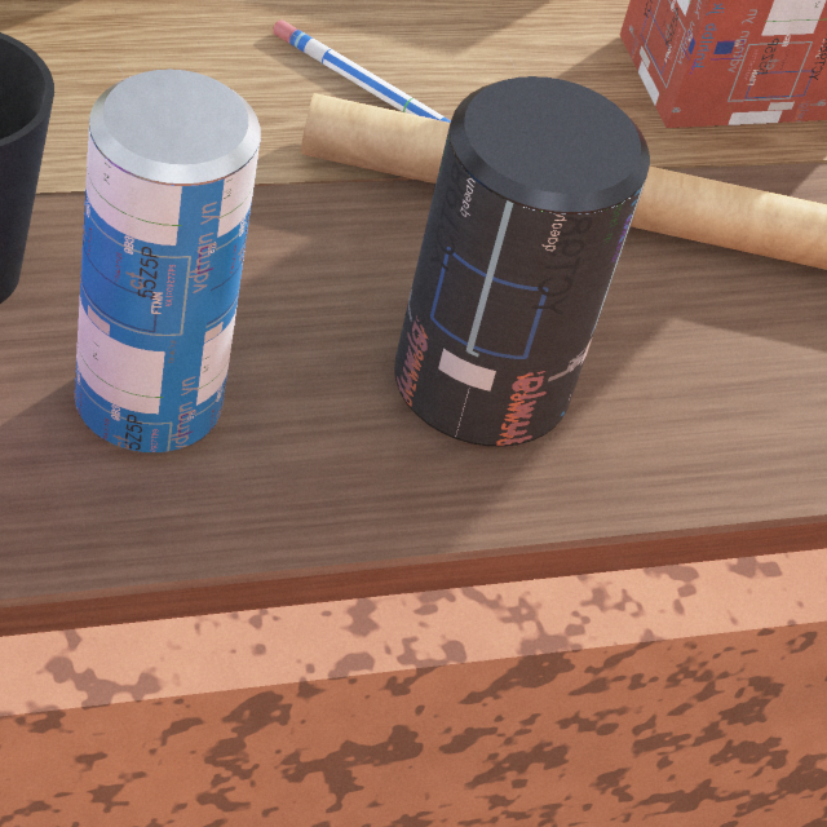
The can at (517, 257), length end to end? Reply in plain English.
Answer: Along its longest axis, the can at (517, 257) measures 13.2 cm.
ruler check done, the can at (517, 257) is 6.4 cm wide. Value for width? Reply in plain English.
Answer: The span of the can at (517, 257) from edge to edge is 6.4 cm.
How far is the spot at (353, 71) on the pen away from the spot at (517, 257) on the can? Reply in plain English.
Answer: The direct distance between the spot at (353, 71) on the pen and the spot at (517, 257) on the can works out to 22.1 cm.
